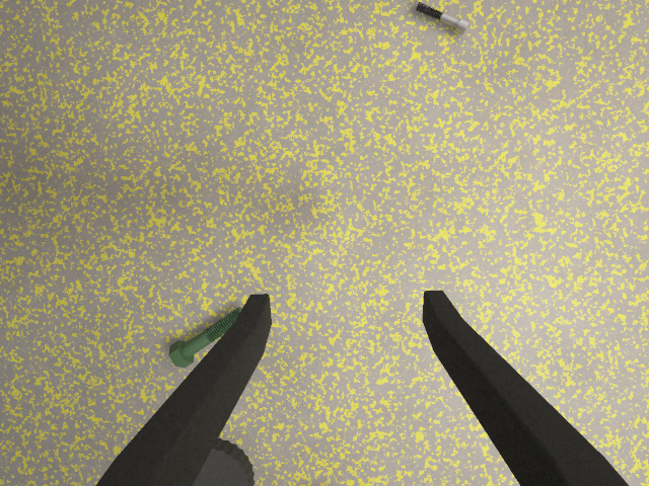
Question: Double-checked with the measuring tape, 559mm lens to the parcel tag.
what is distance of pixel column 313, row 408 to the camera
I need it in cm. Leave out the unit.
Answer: 28

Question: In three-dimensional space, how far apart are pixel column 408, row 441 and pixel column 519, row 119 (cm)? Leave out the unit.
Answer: 22.6

